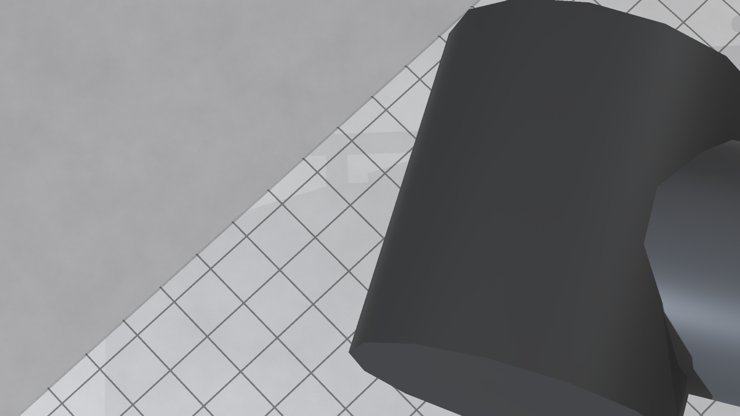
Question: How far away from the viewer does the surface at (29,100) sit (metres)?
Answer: About 1.655 m.

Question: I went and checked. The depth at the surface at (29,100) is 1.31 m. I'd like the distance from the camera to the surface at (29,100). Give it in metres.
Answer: 1.31 m.

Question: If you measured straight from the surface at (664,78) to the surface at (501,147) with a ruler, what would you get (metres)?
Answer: About 0.034 m.

